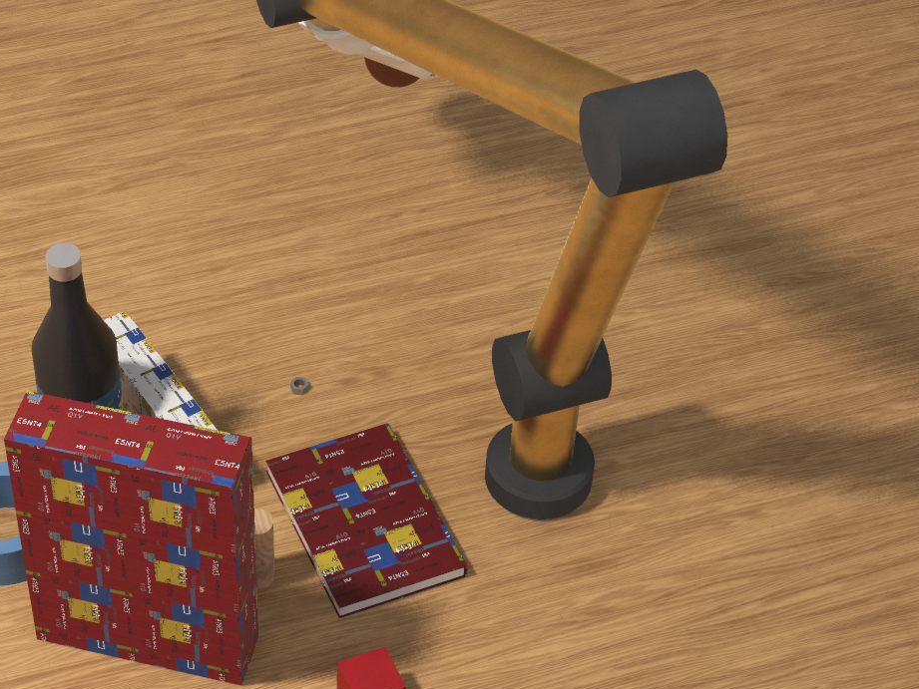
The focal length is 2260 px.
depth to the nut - 2.23m
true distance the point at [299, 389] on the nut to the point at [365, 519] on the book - 0.18m
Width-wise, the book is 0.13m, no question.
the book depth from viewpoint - 2.1m
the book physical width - 0.13m
